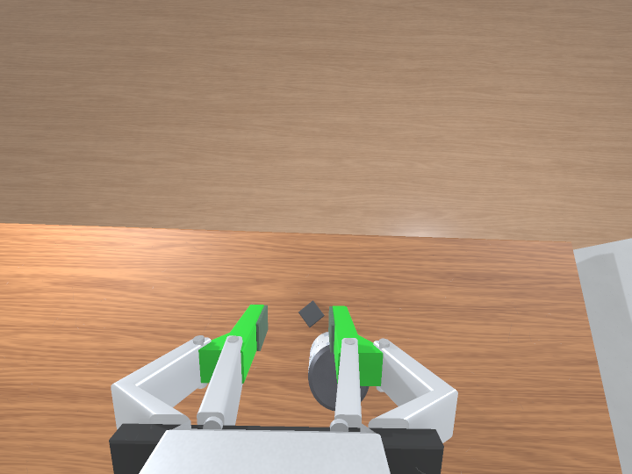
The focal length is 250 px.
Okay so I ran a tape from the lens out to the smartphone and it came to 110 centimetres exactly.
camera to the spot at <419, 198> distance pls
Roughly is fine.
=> 136 centimetres
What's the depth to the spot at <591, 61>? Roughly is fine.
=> 160 centimetres
